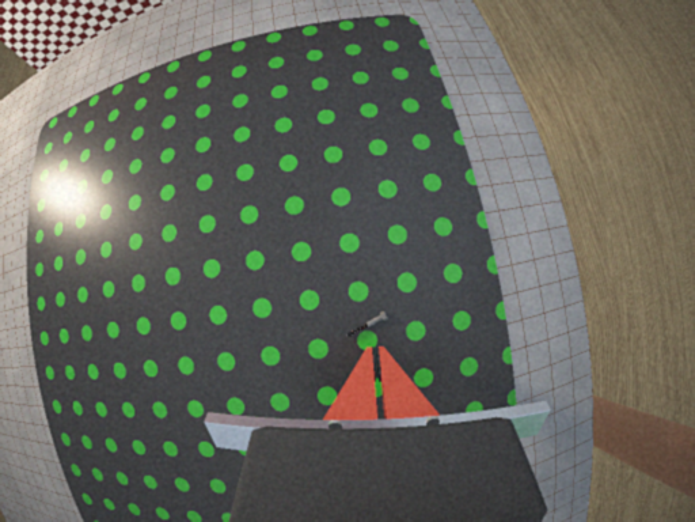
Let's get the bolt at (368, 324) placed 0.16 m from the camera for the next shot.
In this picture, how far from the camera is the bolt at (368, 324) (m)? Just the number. 0.19
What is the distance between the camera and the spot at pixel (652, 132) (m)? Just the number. 0.952
